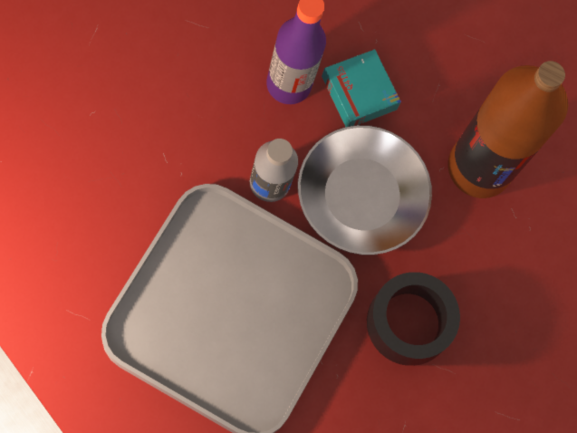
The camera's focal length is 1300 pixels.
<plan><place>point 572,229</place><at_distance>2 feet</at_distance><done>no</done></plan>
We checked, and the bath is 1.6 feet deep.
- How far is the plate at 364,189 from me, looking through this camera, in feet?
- 5.5 feet
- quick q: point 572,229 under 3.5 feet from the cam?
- no
